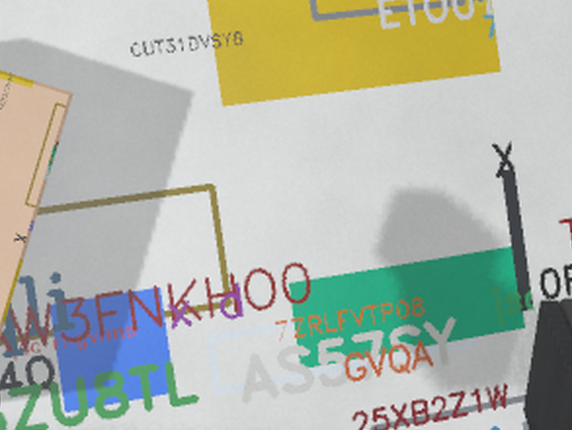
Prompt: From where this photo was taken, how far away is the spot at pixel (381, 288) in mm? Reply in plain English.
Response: The spot at pixel (381, 288) is at a depth of 294mm.

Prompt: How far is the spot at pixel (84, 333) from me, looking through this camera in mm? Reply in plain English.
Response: The depth of the spot at pixel (84, 333) is 276mm.

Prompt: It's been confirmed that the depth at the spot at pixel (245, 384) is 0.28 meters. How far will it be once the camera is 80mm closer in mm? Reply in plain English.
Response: That comes to 200mm.

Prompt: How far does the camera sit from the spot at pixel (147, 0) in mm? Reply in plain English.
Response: The spot at pixel (147, 0) is at a depth of 274mm.

